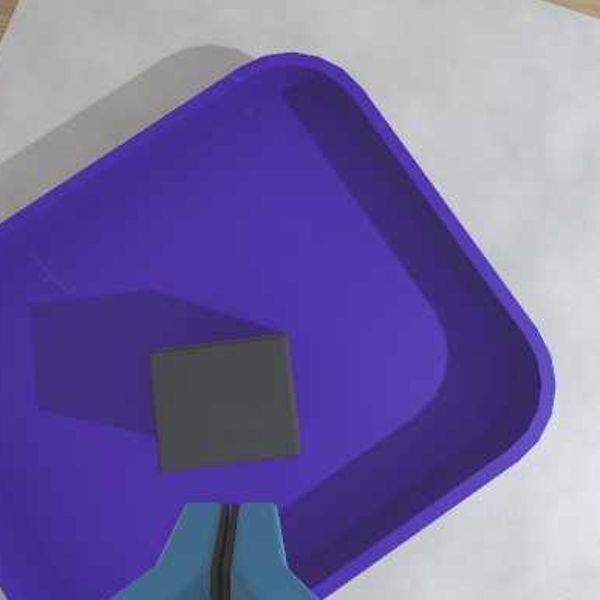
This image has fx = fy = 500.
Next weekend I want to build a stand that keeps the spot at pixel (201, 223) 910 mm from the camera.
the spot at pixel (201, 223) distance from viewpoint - 202 mm
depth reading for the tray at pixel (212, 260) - 201 mm
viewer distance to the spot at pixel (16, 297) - 199 mm
